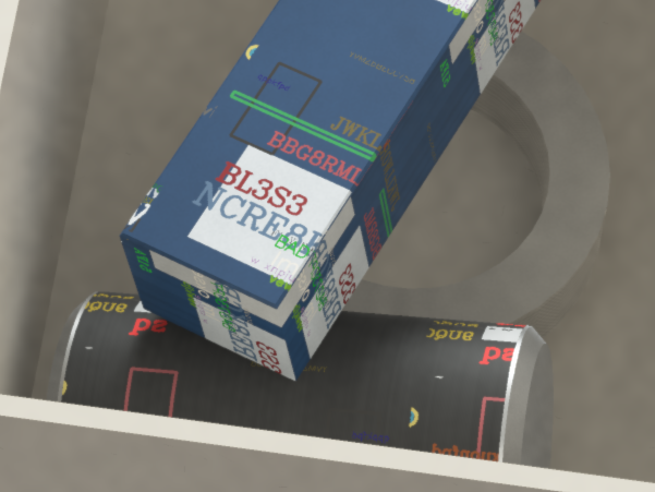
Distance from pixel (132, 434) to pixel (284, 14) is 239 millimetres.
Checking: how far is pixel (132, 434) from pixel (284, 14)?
239 millimetres
